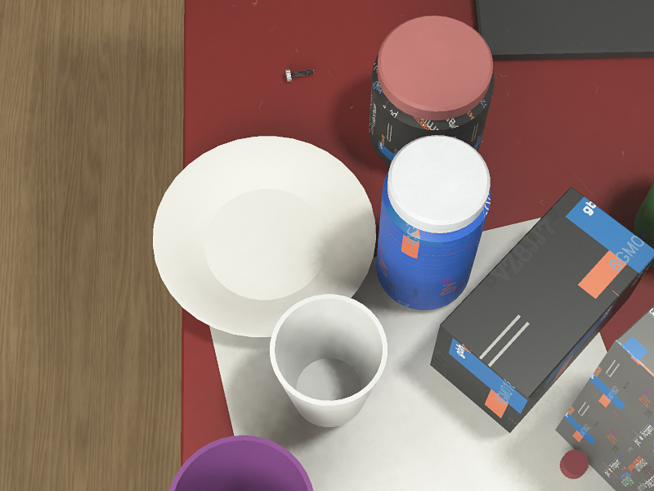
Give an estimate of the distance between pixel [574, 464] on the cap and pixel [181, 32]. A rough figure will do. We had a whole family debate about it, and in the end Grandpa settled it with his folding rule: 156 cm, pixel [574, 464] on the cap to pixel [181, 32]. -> 156 cm.
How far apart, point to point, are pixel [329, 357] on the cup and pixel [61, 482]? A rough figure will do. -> 106 cm.
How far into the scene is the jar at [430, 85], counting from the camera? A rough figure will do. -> 93 cm.
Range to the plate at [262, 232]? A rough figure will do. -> 100 cm.
